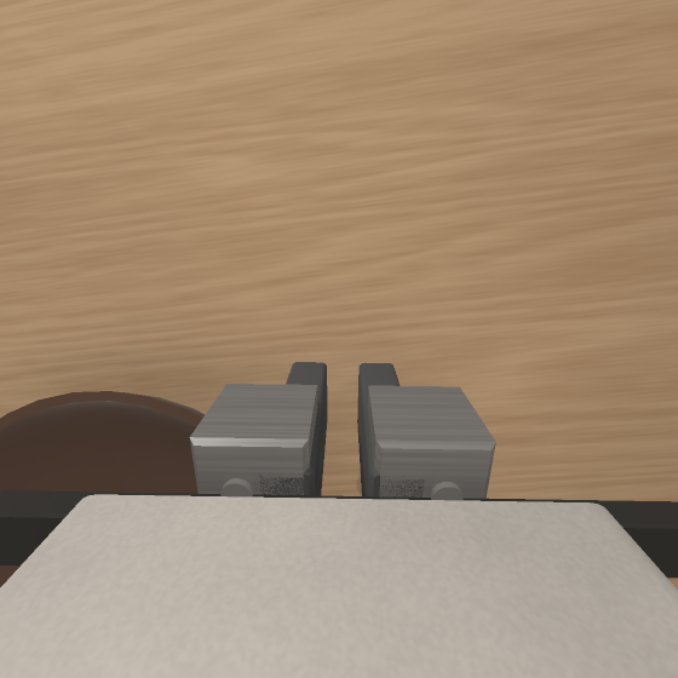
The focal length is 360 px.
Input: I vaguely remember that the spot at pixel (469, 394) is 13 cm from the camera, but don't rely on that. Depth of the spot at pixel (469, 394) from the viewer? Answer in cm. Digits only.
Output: 13.2
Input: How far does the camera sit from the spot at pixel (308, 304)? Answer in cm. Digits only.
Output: 13.1
